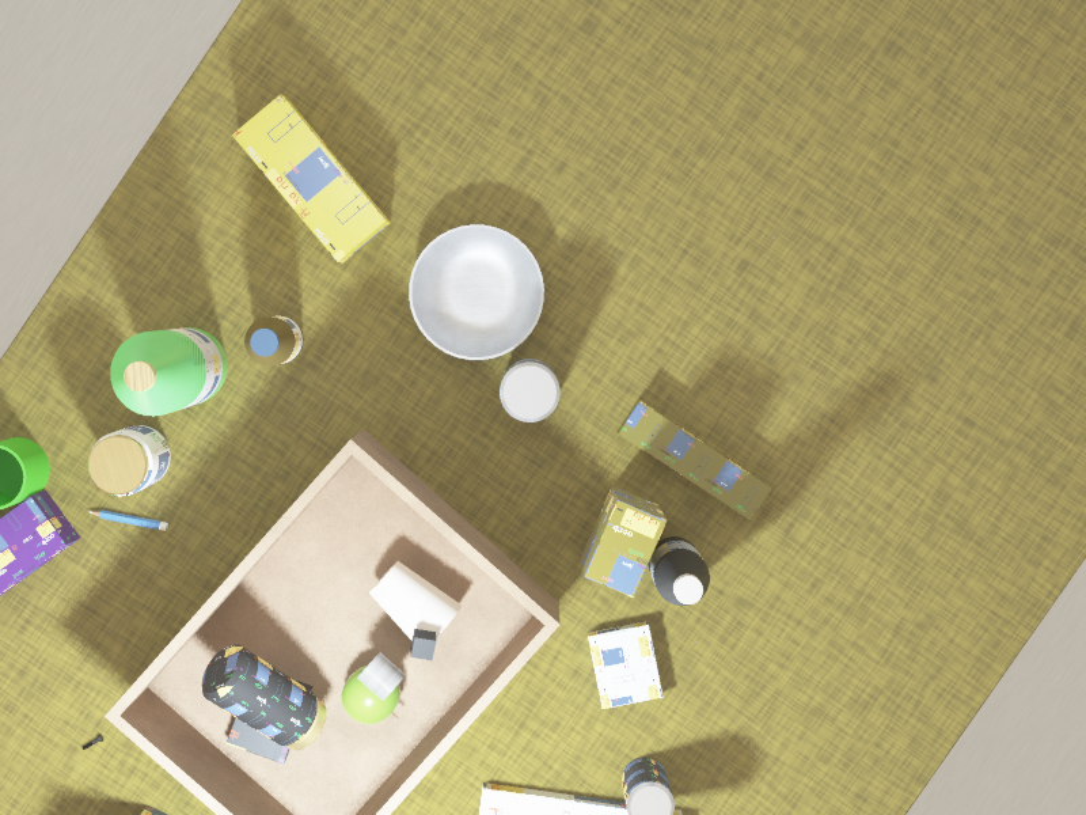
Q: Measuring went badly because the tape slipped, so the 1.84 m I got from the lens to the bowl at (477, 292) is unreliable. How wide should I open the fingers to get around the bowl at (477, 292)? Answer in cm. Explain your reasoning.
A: Distance from the camera ≈ 240.7 cm
Edges: (428, 244), (523, 338)
Span in pixels = √((523 − 428)² + (338 − 244)²) = 134 px
Focal length ≈ 2130 px
True span = distance from the camera × span in pixels ÷ focal length = 240.7 × 134 ÷ 2130 = 15.1 cm
